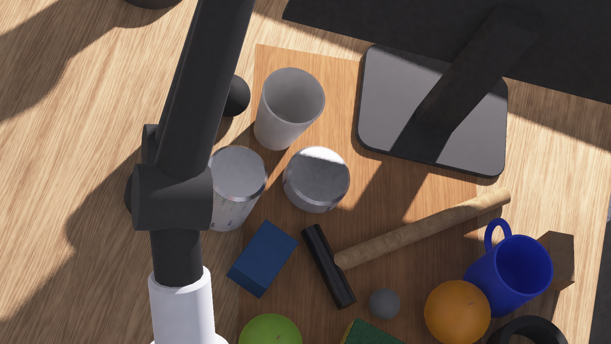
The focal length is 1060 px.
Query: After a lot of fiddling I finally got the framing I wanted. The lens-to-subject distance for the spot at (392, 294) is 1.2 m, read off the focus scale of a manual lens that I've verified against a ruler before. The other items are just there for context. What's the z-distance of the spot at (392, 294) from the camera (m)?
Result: 1.2 m
